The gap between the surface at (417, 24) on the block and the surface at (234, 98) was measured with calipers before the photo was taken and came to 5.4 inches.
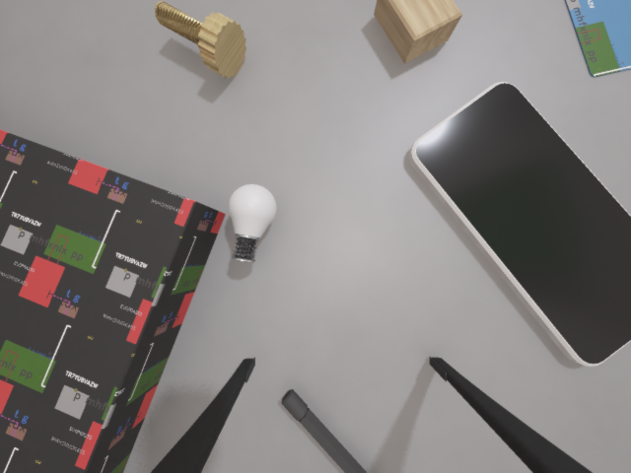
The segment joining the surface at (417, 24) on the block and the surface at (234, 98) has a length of 5.4 inches.
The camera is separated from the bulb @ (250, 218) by 5.7 inches.
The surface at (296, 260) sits 6.7 inches from the camera.
